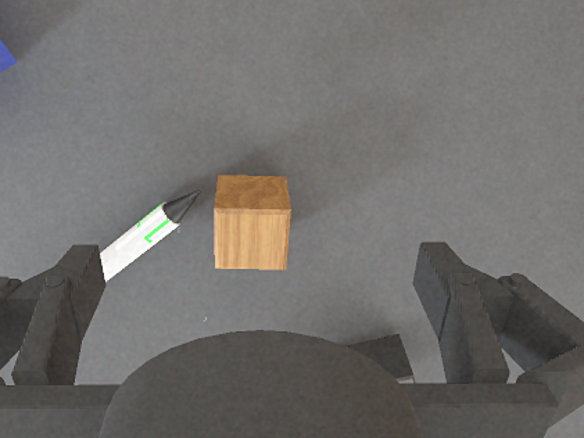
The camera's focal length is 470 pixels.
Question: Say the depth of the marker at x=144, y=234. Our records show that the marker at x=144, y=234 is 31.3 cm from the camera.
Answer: The answer is 31.3 cm.

